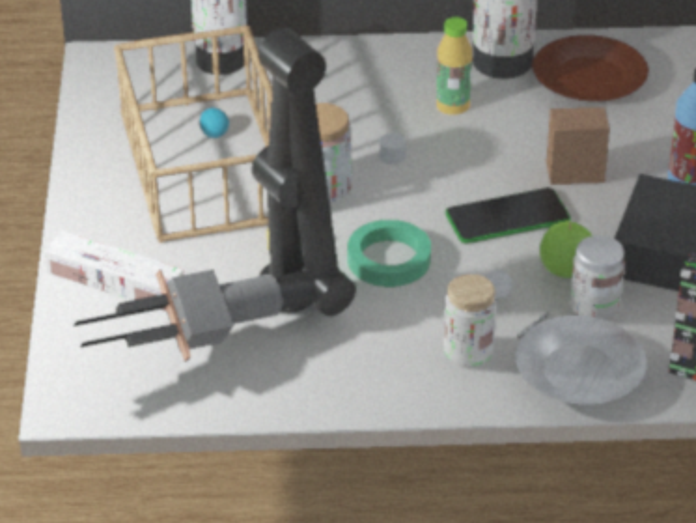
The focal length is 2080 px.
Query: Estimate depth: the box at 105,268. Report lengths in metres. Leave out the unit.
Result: 2.65
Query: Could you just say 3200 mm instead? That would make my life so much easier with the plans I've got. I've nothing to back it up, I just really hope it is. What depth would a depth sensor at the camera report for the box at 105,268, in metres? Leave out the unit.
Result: 2.65
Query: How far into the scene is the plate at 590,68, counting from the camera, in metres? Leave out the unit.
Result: 3.03
